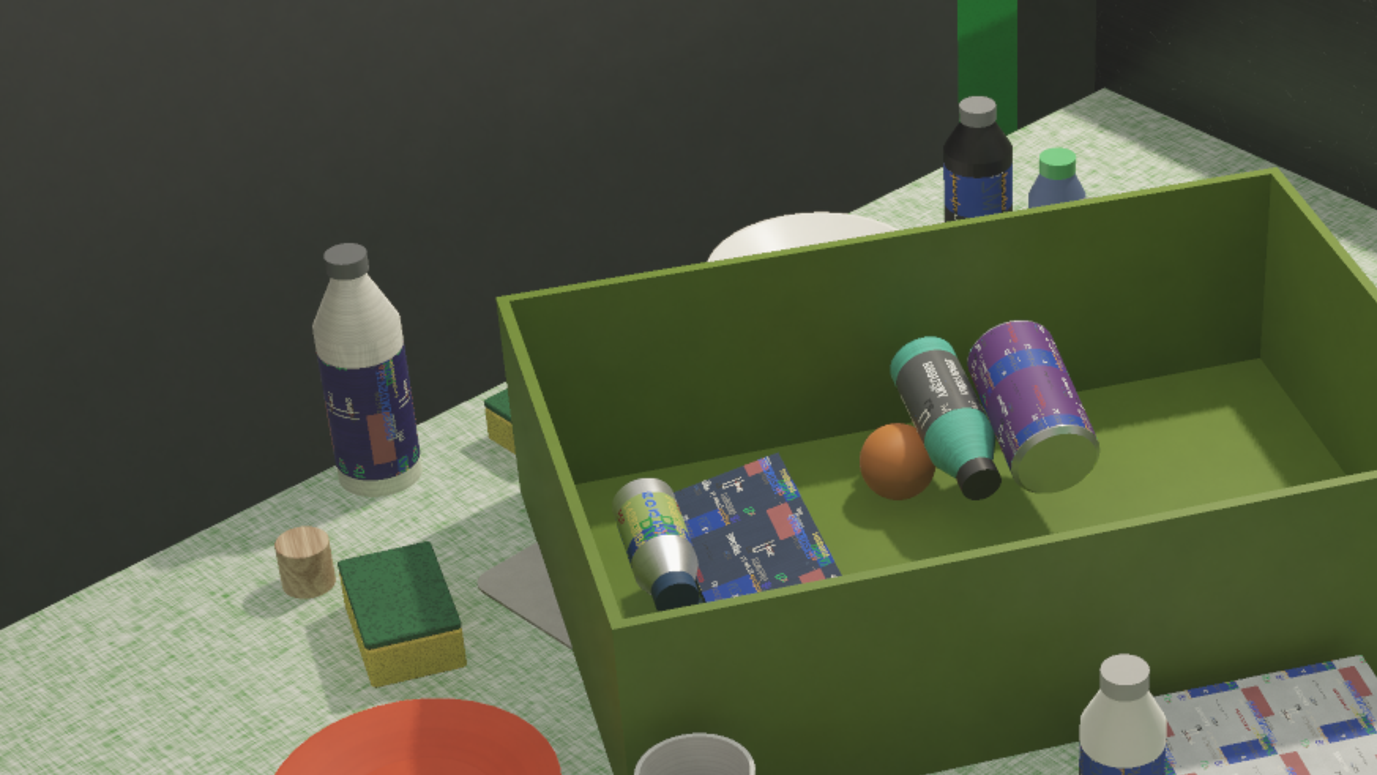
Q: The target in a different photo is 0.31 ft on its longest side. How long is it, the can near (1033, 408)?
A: 0.4 ft
